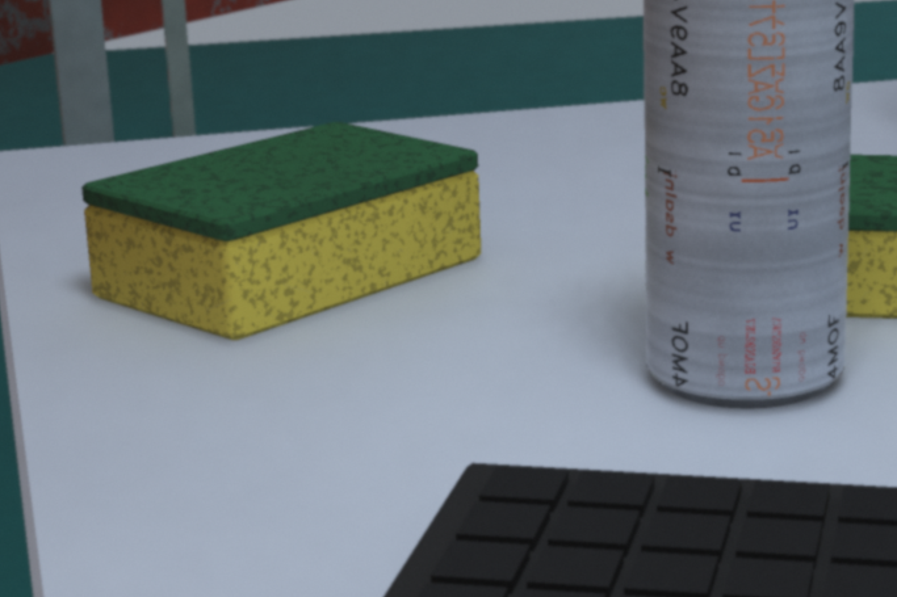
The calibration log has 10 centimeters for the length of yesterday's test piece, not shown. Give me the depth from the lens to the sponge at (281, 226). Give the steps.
Real span ≈ 11.9 cm
Edges: (90, 278), (478, 183)
Span in the image = √((478 − 90)² + (278 − 183)²) = 399 px
Focal length ≈ 1990 px
Depth = focal length × real span / span in the image = 1990 × 11.9 / 399 = 59.4 cm
